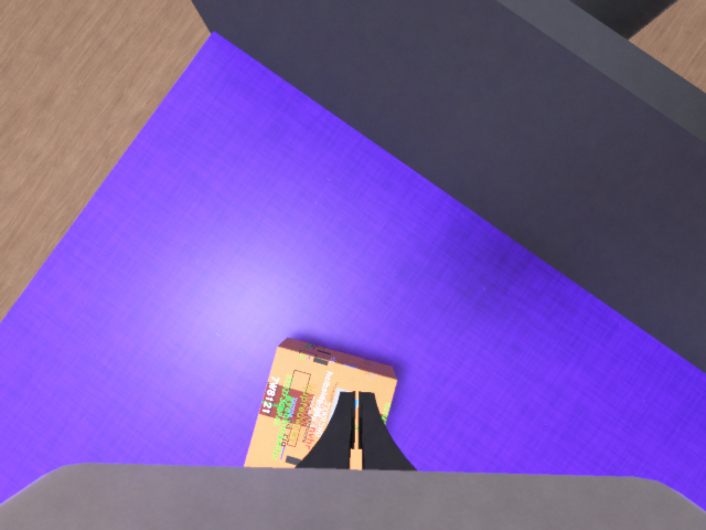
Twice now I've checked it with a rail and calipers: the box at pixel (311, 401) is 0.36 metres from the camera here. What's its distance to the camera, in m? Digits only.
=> 0.36
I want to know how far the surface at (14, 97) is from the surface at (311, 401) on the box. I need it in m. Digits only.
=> 1.731
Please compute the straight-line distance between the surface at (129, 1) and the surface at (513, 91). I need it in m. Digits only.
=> 1.704
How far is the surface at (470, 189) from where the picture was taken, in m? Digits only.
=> 0.367
